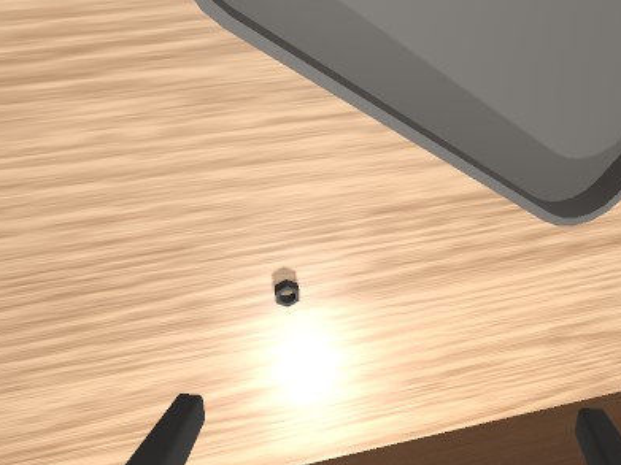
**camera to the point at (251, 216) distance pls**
353 millimeters.

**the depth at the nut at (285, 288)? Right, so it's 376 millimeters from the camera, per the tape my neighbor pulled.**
376 millimeters.

